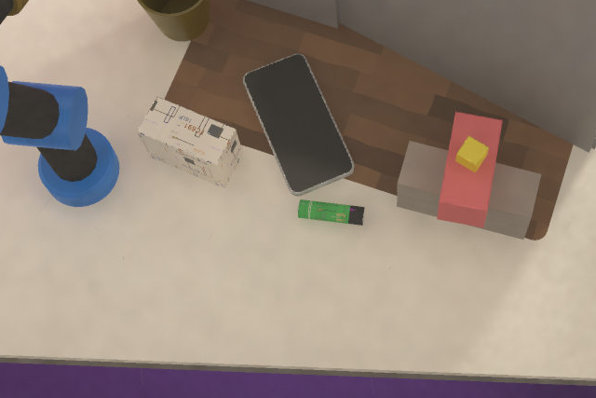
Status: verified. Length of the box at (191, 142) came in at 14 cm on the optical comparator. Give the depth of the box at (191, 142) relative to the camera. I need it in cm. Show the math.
Physical size = 14.0 cm (from the question)
Edges: (142, 121), (237, 161)
Size in the image = √((237 − 142)² + (161 − 121)²) = 103 px
Focal length ≈ 1210 px
Distance from the camera = focal length × physical size ÷ size in the image = 1210 × 14.0 ÷ 103 = 164.5 cm
